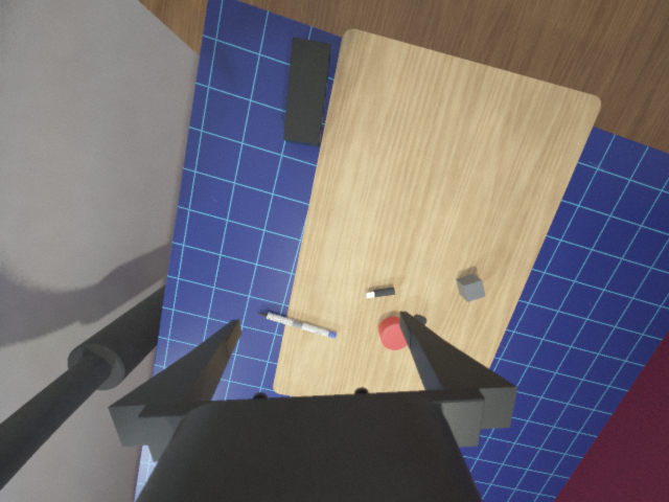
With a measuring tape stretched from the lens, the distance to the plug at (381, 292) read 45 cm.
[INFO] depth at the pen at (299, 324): 47 cm
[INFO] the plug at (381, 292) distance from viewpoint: 45 cm
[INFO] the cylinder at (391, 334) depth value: 46 cm
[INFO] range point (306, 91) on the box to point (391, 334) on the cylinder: 37 cm
